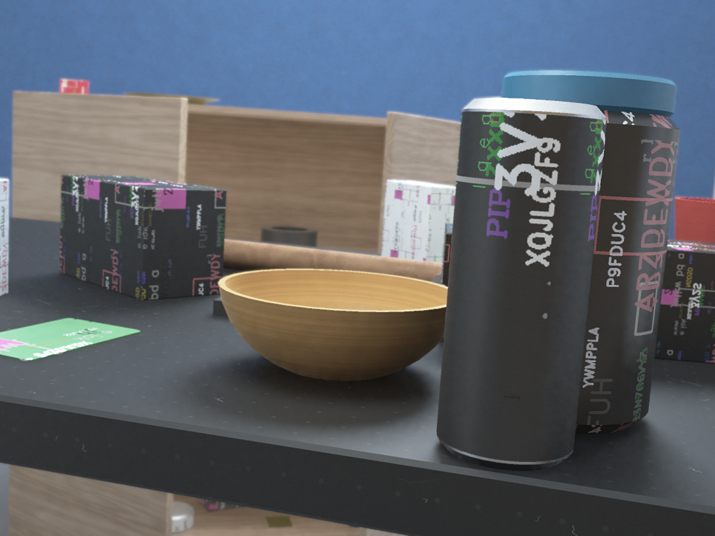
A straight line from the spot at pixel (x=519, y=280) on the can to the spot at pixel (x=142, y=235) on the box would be 34.8cm long.
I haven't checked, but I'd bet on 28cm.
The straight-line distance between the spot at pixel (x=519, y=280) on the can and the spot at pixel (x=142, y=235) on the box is 34.8cm.
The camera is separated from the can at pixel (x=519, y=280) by 31.3cm.
